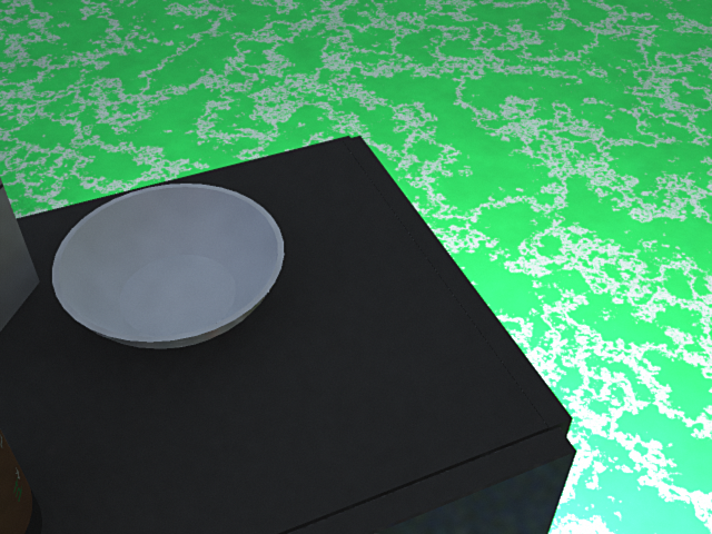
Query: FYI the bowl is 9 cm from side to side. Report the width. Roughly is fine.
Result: 9 cm
